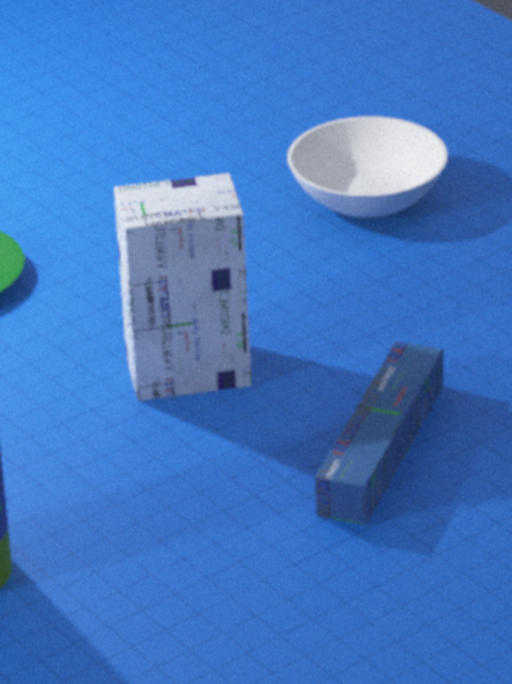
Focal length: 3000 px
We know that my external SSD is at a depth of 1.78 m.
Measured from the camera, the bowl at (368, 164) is 2.73 m away.
